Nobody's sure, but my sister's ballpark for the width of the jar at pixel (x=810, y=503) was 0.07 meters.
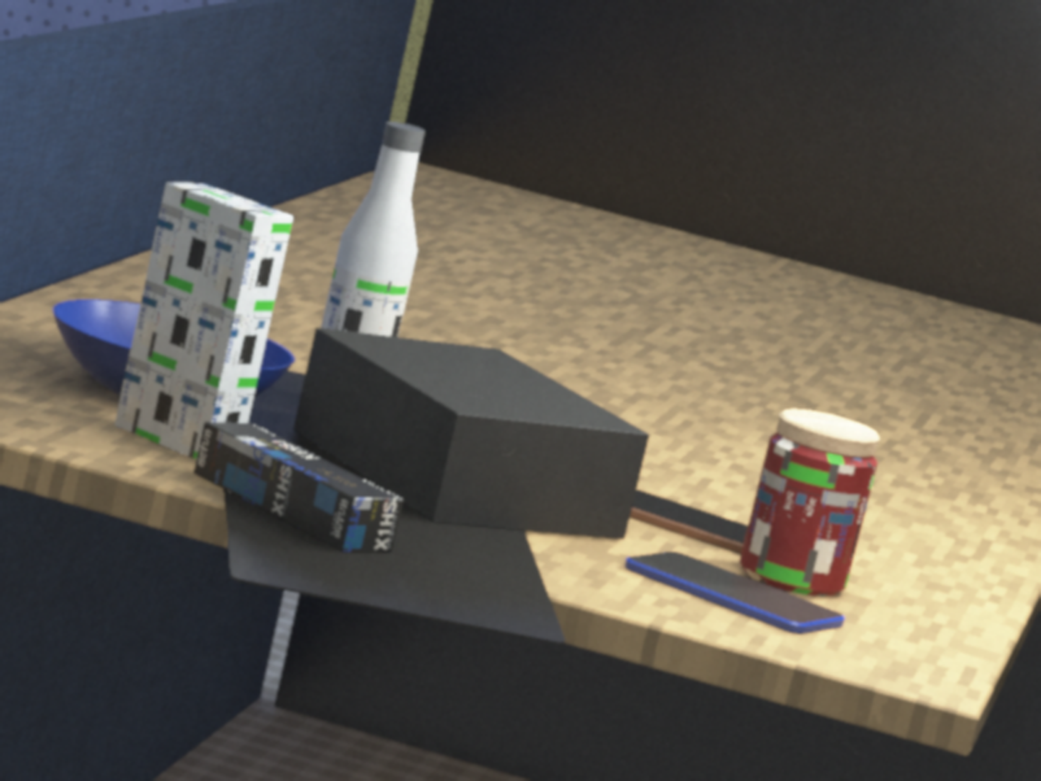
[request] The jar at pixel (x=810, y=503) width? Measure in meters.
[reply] 0.08 meters
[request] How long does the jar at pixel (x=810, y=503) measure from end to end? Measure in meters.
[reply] 0.13 meters
